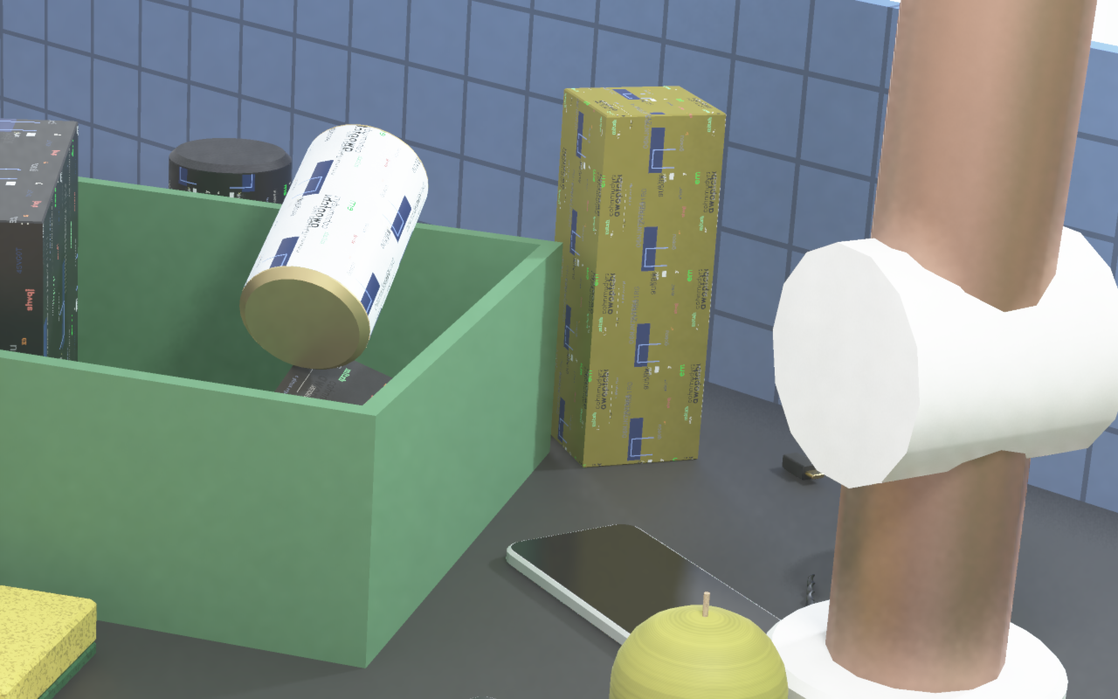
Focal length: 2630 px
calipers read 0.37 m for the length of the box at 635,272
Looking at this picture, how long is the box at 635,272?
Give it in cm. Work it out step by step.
Actual span ≈ 37.0 cm (as stated)
There's nothing to calculate: the length is 37.0 cm.
